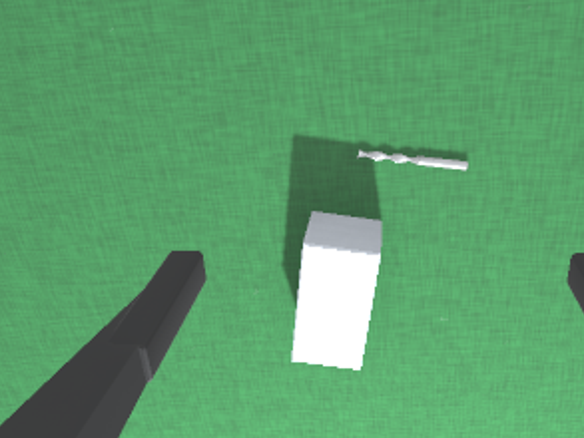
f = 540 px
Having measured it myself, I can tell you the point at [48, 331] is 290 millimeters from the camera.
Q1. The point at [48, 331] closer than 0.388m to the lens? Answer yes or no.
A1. Yes

